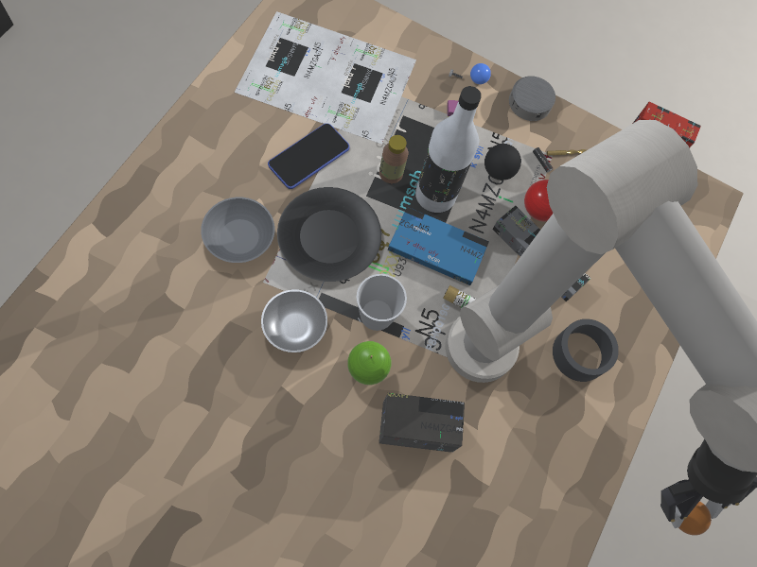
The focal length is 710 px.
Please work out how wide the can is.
Approx. 8.1 cm
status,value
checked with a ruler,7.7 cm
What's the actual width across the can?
7.7 cm
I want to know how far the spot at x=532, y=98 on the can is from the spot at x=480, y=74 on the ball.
Approx. 10.5 cm
